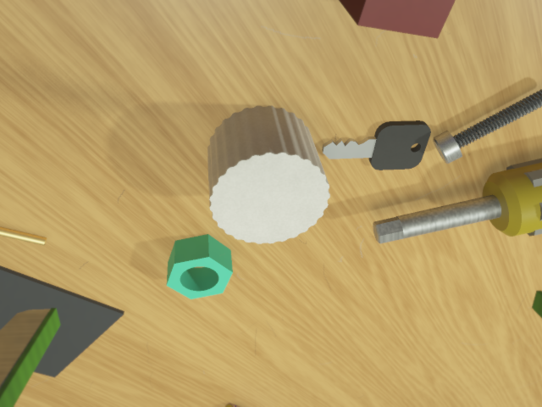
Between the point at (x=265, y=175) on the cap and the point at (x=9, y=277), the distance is 13.2 centimetres.
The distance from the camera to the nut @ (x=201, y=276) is 20.3 centimetres.
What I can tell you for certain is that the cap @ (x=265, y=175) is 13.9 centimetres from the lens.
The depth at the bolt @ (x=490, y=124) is 16.5 centimetres.
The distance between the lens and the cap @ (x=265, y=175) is 13.9 centimetres.
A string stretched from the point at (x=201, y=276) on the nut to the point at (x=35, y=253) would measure 7.2 centimetres.
